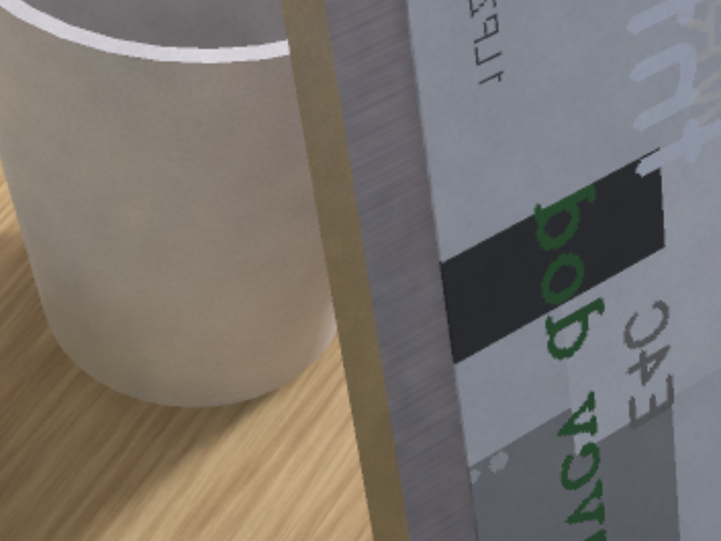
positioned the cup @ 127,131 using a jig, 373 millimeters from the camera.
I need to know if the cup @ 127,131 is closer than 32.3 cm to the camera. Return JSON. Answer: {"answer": false}
